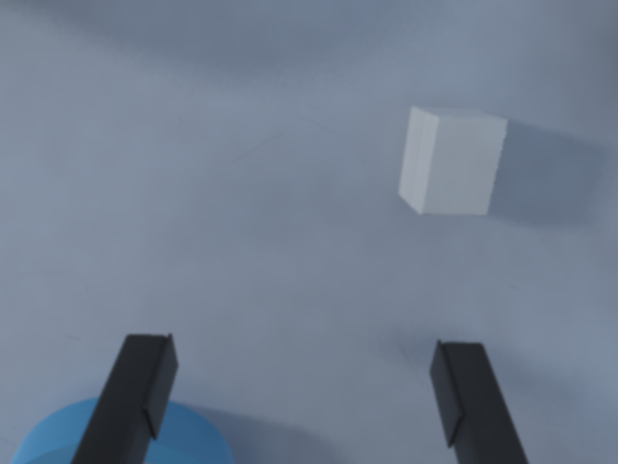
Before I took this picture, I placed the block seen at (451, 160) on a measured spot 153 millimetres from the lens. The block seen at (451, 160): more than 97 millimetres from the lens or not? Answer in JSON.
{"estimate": true}
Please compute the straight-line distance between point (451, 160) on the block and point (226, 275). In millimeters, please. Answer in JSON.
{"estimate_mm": 94}
